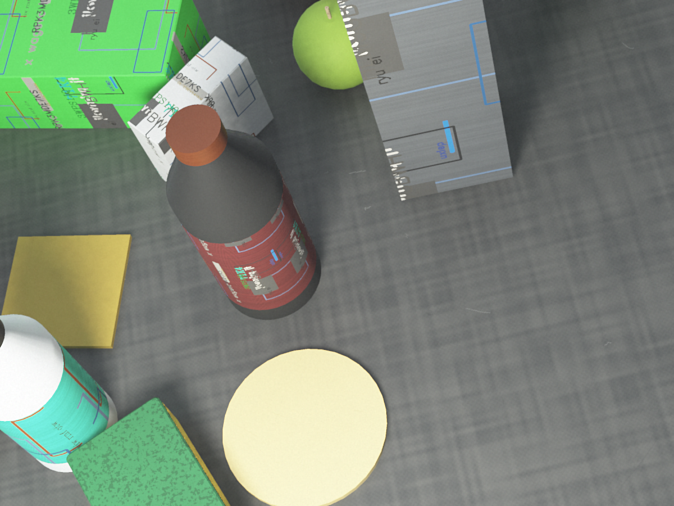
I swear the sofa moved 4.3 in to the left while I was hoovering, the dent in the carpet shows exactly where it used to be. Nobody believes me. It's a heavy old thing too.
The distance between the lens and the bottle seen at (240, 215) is 28.8 in.
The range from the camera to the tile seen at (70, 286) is 34.4 in.
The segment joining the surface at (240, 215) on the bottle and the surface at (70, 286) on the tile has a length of 7.5 in.
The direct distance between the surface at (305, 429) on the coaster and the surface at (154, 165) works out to 8.3 in.
